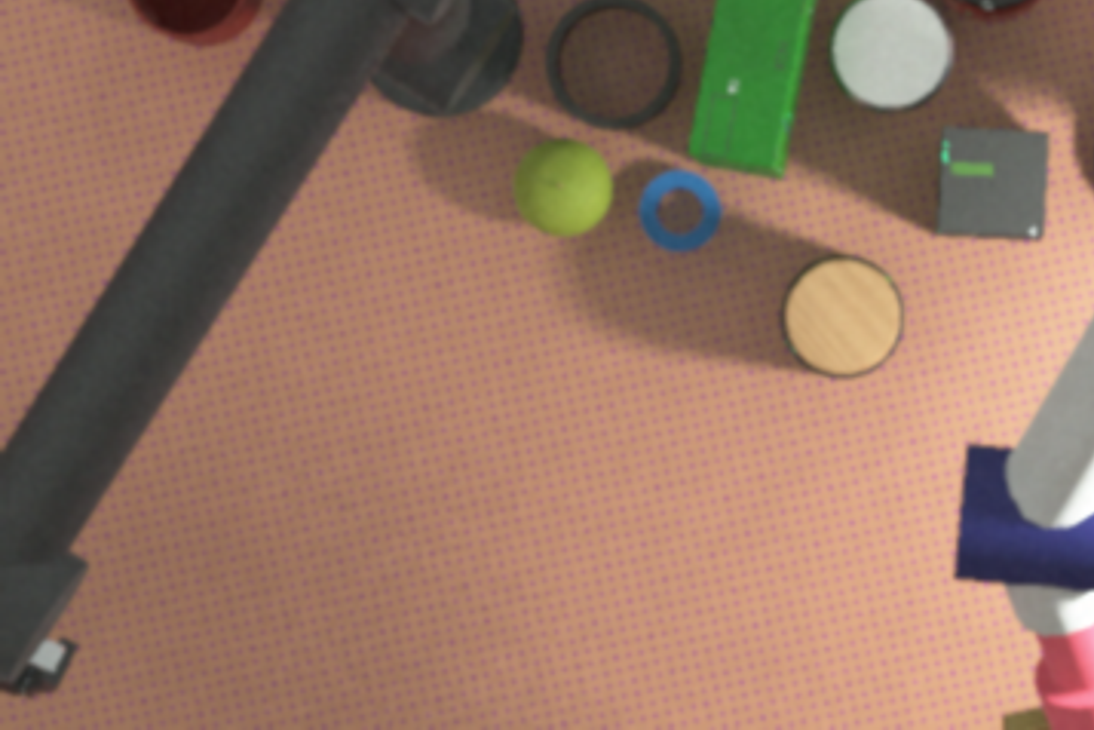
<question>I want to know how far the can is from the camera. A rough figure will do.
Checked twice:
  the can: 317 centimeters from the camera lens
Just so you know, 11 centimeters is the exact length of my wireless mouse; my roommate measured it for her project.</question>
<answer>317 centimeters</answer>
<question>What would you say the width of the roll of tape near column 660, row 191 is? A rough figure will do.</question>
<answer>4 centimeters</answer>
